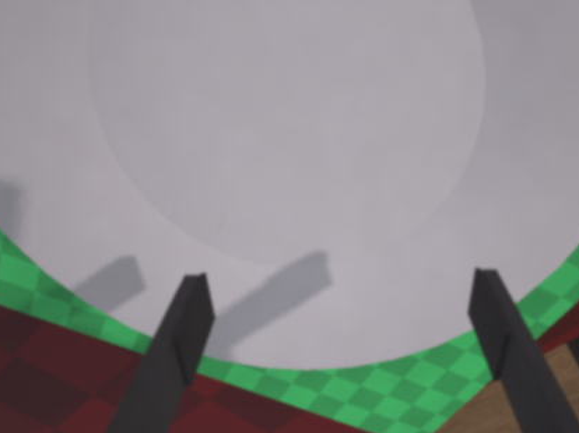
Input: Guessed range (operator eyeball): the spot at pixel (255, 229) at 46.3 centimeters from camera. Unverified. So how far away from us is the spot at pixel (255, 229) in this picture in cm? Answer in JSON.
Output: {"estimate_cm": 18.1}
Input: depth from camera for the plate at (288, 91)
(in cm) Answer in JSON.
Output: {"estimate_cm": 15}
